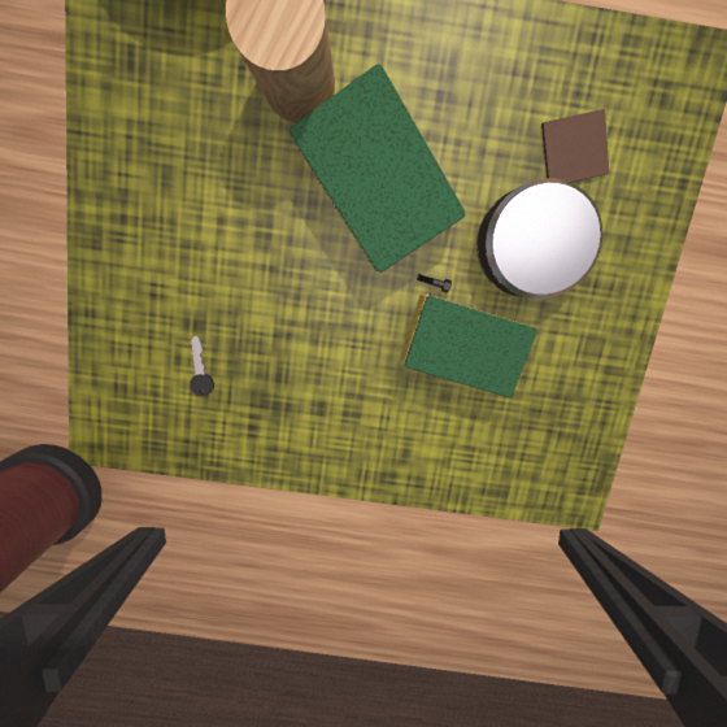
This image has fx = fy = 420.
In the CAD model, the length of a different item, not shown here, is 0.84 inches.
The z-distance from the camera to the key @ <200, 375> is 14 inches.
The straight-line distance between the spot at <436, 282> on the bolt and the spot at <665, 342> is 8 inches.
